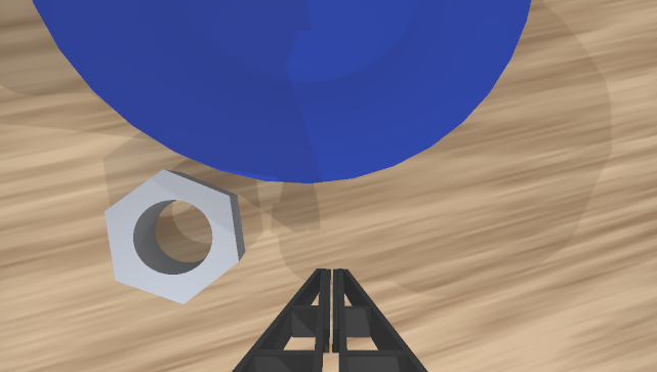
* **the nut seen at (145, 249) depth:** 13 centimetres
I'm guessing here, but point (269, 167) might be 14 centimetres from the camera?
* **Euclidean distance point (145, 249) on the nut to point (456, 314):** 12 centimetres
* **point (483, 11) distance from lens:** 14 centimetres
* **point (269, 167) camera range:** 13 centimetres
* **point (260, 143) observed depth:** 13 centimetres
